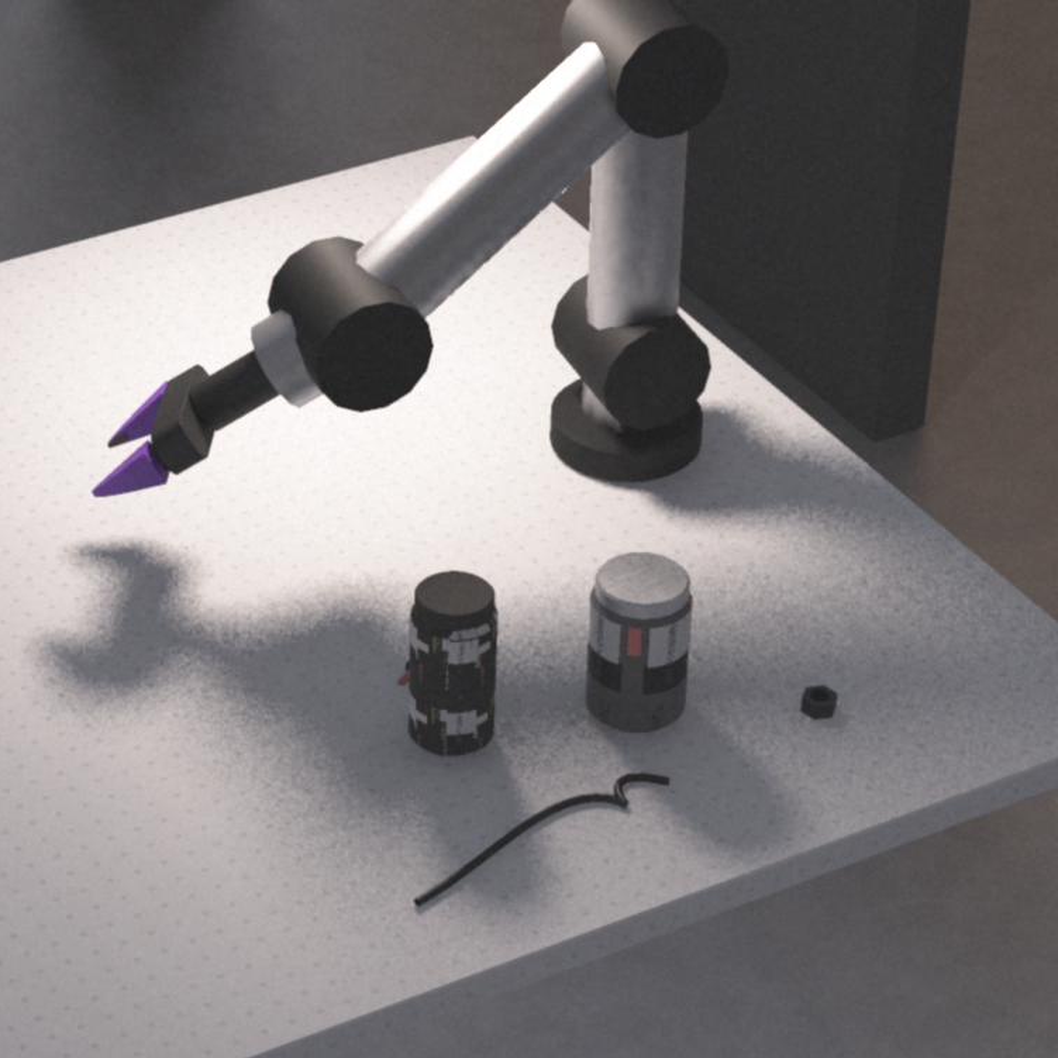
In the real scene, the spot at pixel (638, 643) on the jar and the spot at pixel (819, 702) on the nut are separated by 0.17 m, point to point.
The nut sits 2.98 m from the camera.
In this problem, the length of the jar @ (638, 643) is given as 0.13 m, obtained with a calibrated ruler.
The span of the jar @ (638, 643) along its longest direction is 0.13 m.
